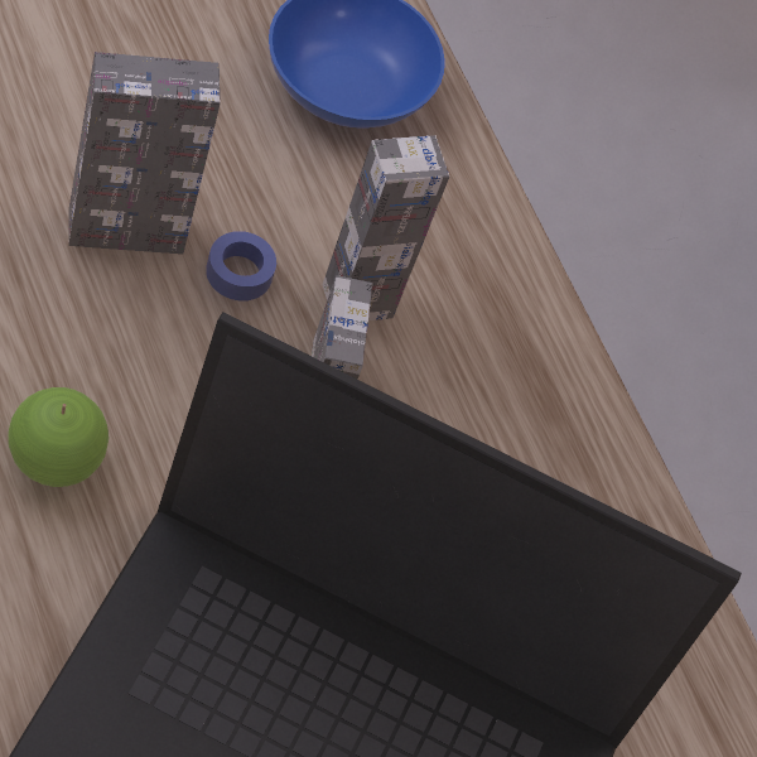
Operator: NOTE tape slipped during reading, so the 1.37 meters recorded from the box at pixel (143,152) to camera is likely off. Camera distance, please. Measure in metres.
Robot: Somewhere near 1.53 meters.
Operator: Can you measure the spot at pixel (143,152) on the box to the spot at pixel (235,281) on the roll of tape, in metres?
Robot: Straight line: 0.14 meters.
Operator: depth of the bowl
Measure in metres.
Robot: The bowl sits about 1.78 meters away.
